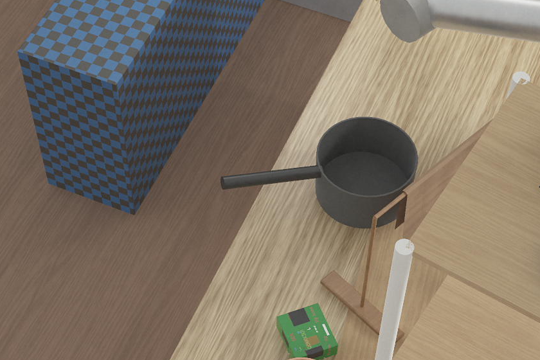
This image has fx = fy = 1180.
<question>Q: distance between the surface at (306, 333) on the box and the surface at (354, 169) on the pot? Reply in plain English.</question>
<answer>The vector from the surface at (306, 333) on the box to the surface at (354, 169) on the pot has a length of 0.36 metres.</answer>
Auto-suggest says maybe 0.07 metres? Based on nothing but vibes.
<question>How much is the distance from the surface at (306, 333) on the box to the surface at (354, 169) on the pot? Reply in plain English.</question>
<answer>The segment joining the surface at (306, 333) on the box and the surface at (354, 169) on the pot has a length of 0.36 metres.</answer>
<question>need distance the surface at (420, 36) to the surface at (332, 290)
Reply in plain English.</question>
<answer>The segment joining the surface at (420, 36) and the surface at (332, 290) has a length of 0.45 metres.</answer>
